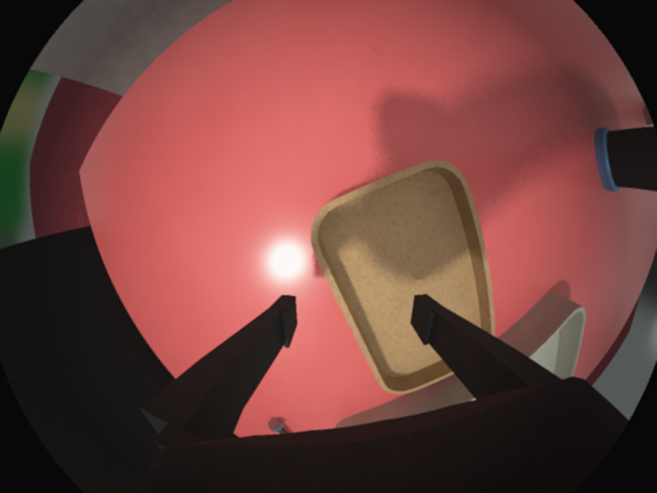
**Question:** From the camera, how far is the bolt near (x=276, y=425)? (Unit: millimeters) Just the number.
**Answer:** 177

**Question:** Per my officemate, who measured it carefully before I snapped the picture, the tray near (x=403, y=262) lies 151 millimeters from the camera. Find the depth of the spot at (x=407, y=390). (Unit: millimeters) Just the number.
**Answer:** 155

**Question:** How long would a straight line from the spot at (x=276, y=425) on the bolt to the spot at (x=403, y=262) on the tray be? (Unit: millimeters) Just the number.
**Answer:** 236

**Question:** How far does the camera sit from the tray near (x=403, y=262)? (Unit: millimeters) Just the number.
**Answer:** 151

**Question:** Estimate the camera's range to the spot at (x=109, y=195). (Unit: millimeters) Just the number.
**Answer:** 158

